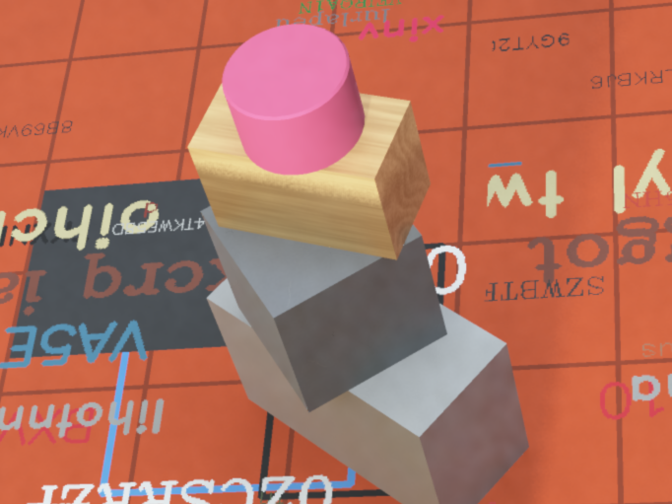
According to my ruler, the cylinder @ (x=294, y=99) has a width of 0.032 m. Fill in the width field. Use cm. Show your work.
Actual size ≈ 3.2 cm (your figure)
Answer: 3.2 cm
